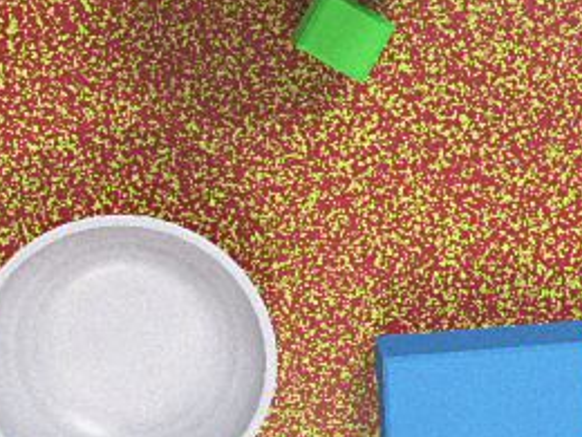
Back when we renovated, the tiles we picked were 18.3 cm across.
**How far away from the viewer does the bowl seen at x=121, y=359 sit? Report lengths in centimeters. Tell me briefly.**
39.9 cm from the camera.

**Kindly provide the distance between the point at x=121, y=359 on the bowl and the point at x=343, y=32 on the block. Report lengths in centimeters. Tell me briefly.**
Around 12 cm, point to point.

